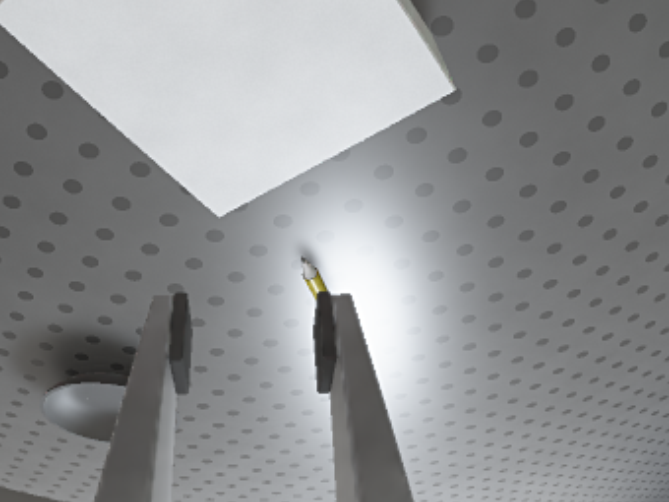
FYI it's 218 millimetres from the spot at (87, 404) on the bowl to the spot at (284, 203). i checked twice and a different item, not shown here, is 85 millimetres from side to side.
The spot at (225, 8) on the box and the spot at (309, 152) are 58 millimetres apart.
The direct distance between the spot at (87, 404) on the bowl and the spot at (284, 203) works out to 218 millimetres.
